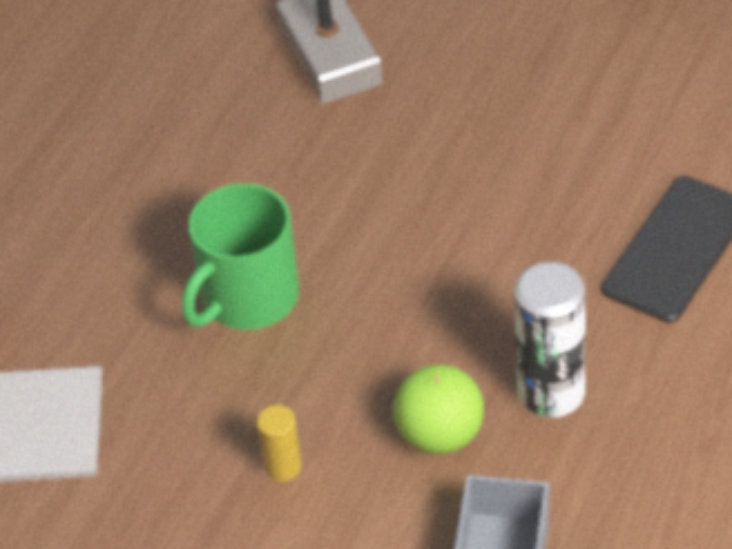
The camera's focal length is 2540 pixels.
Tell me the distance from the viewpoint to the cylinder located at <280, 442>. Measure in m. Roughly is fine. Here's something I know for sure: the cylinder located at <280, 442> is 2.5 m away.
2.5
